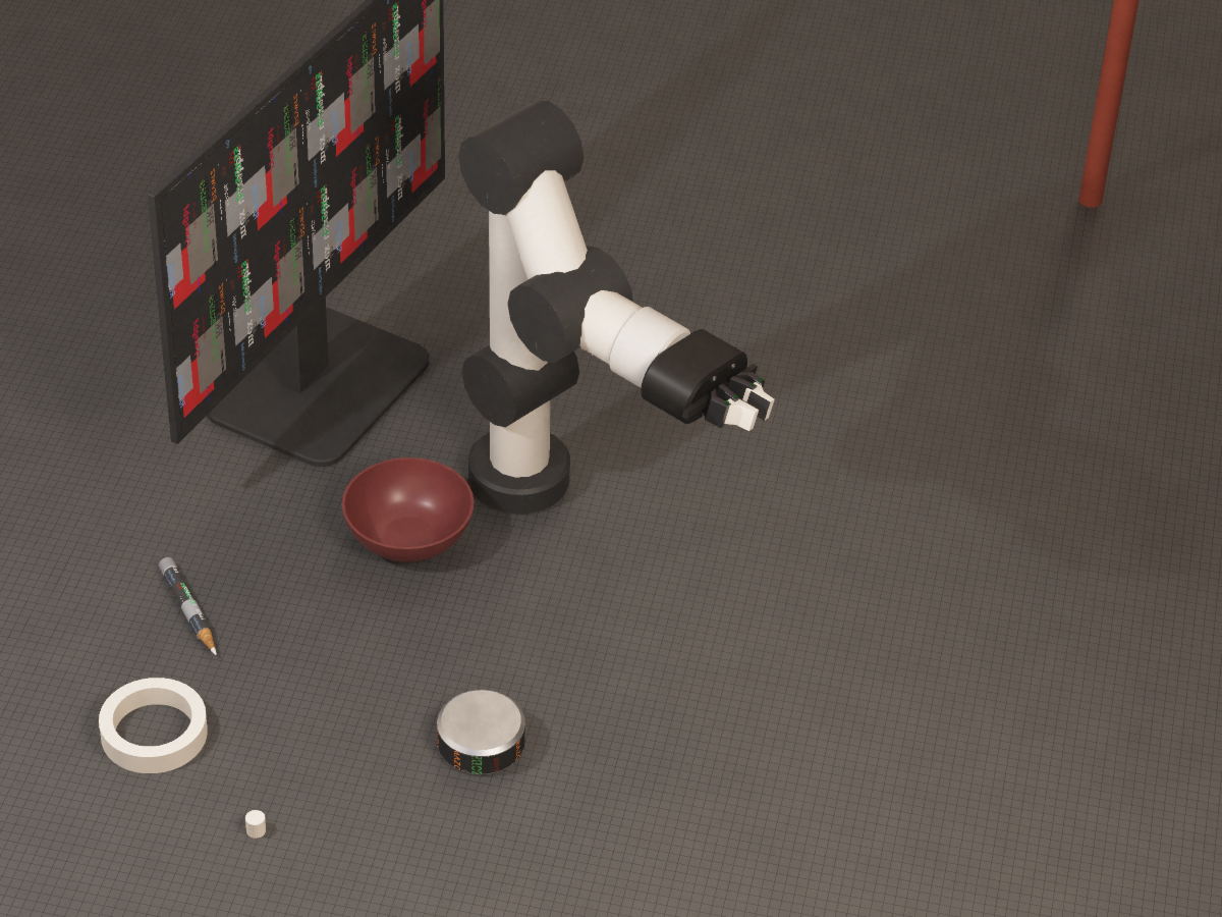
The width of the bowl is 0.13 metres.
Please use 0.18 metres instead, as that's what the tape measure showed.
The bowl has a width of 0.18 metres.
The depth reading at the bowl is 4.16 metres.
